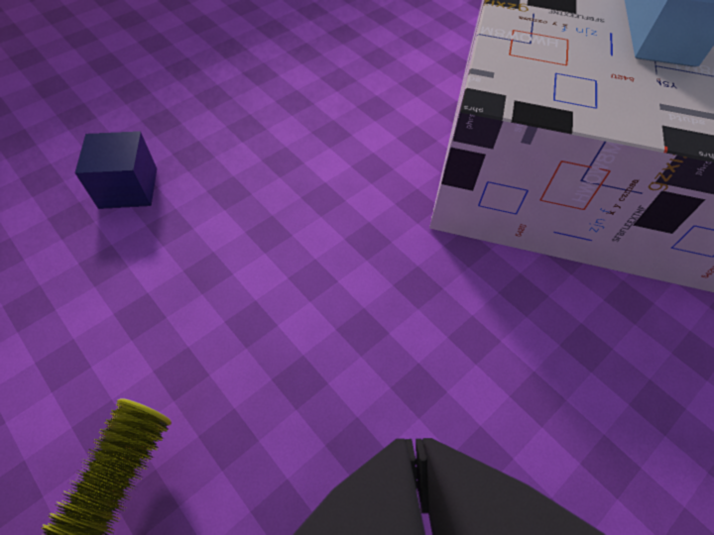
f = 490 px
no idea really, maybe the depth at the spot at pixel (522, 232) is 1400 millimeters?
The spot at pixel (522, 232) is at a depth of 224 millimeters.
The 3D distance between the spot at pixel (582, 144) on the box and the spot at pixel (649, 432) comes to 115 millimeters.
